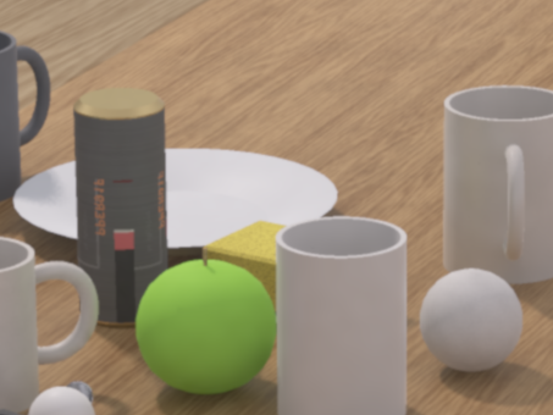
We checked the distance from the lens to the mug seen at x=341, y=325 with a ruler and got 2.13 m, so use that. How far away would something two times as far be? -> It works out to 4.26 m.
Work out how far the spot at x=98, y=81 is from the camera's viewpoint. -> The range from the camera to the spot at x=98, y=81 is 2.94 m.
